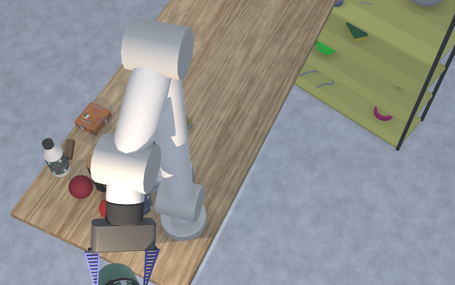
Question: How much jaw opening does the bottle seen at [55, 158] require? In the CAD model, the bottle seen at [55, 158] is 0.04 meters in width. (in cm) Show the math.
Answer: Real span ≈ 4.0 cm (given)
No estimate is needed, so the answer is 4.0 cm.
